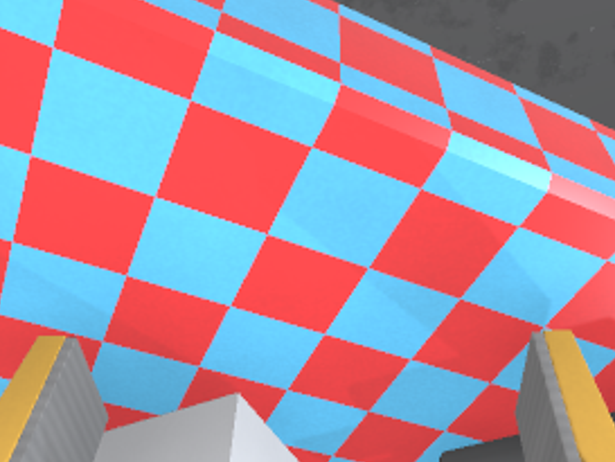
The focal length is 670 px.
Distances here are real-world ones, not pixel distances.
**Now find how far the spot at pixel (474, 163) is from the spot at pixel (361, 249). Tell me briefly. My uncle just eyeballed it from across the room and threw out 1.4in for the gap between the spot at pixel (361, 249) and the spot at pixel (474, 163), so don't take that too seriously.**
Looks like 0.8in.

